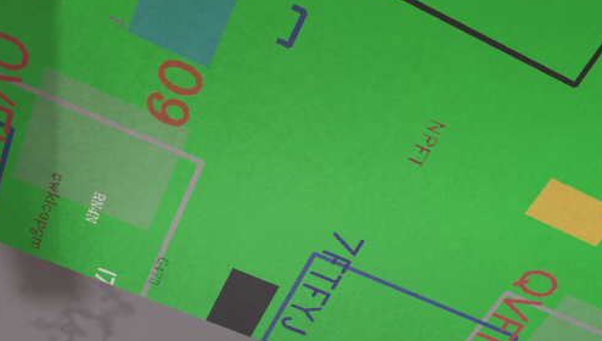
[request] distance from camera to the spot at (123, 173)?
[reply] About 9 cm.
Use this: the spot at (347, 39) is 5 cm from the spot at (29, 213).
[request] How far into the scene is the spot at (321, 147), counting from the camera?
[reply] About 9 cm.
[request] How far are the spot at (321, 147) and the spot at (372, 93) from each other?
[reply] About 1 cm.
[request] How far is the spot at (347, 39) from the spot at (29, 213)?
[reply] 5 cm.
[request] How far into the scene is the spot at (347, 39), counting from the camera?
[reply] About 8 cm.
